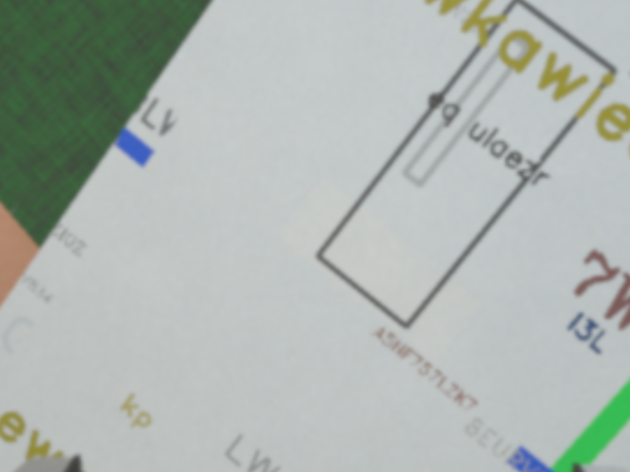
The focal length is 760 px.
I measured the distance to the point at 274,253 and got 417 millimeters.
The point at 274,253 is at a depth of 417 millimeters.
